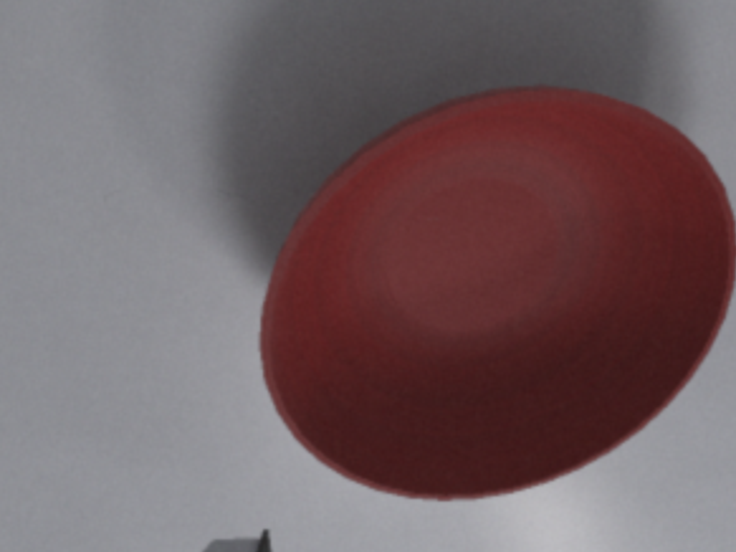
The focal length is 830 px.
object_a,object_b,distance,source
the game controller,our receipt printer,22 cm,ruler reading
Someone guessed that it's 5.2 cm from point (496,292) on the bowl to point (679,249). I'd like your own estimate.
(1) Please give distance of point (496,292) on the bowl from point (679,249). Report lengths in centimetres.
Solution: 7 centimeters.
